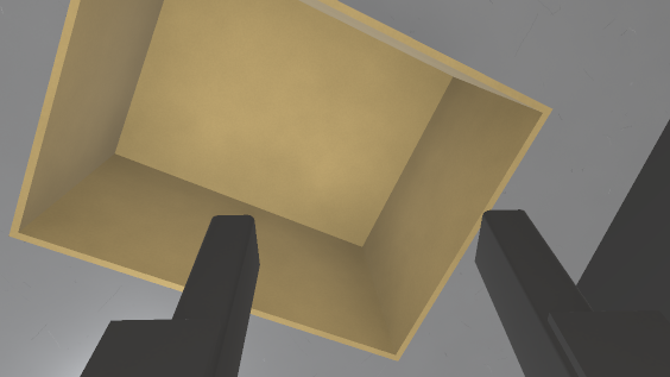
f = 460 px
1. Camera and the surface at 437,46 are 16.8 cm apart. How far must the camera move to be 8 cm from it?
8.8 cm
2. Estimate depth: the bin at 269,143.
17.3 cm
